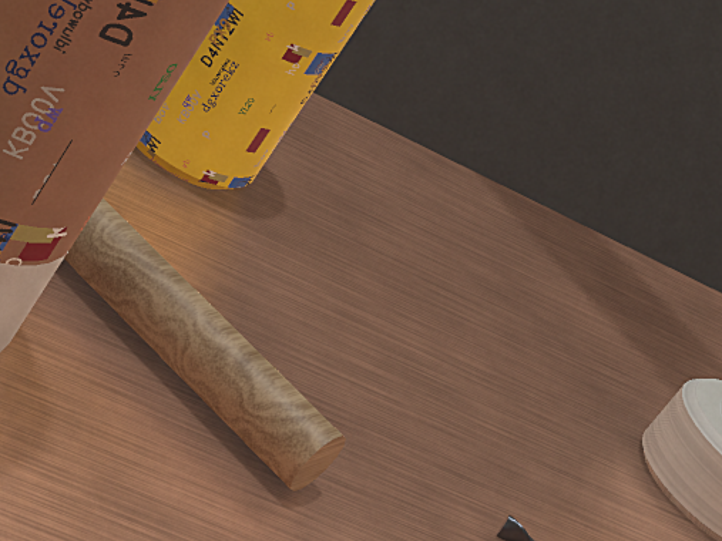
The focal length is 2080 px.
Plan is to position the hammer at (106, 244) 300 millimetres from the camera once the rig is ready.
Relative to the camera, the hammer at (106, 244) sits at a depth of 701 millimetres.
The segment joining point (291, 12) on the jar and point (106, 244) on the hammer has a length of 139 millimetres.
